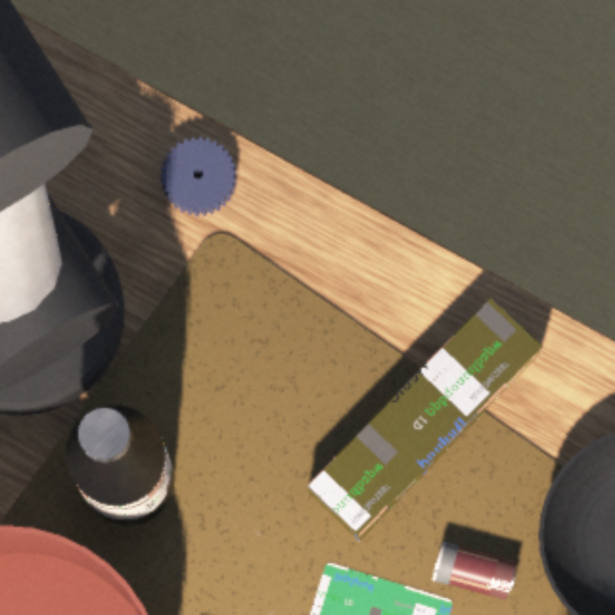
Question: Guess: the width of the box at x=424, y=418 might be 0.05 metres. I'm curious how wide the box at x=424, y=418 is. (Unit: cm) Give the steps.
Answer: Distance ~ 229.0 cm
Opposite edges: (399, 393), (451, 444)
Size in the image = sqrt((451 - 399)**2 + (444 - 393)**2) = 73 px
Focal length ~ 3570 px
Actual size = distance * size in the image / focal length = 229.0 * 73 / 3570 = 4.7 cm
